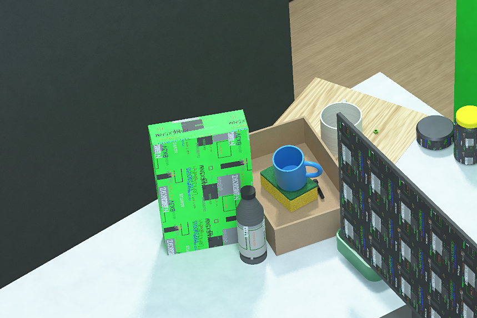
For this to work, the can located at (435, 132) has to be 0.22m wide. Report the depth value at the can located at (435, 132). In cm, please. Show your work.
Actual size: about 8.2 cm
Edges: (416, 132), (453, 132)
Size in pixels = 453 - 416 = 37 px
Focal length: about 1750 px
Depth = focal length * actual size / size in pixels = 1750 * 8.2 / 37 = 387.8 cm
